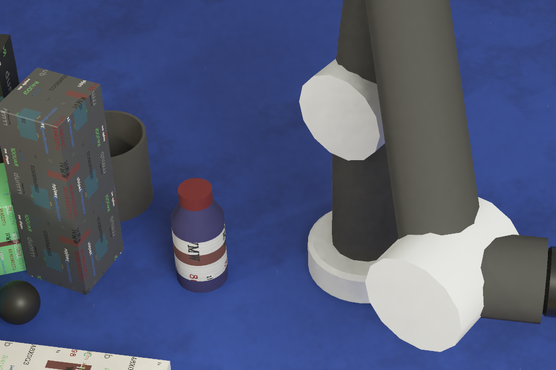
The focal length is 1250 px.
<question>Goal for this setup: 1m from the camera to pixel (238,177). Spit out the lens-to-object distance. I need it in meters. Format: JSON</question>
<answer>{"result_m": 1.272}</answer>
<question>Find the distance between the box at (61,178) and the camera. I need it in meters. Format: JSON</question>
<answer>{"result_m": 1.06}</answer>
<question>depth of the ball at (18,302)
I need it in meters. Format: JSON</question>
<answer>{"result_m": 1.096}</answer>
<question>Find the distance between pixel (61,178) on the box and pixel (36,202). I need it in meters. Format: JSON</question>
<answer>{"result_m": 0.049}</answer>
